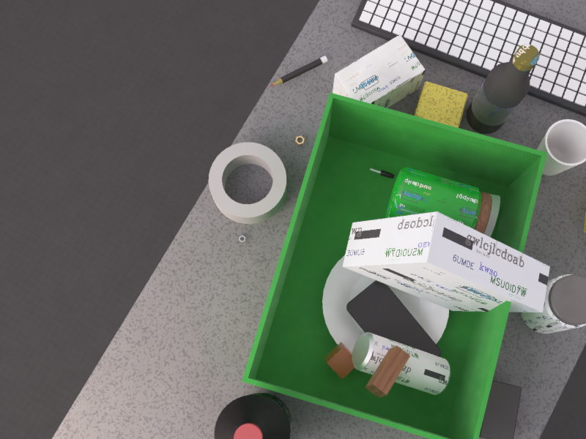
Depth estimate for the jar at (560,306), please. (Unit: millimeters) 1017 millimeters or so.
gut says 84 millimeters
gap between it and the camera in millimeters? That's 1017 millimeters.
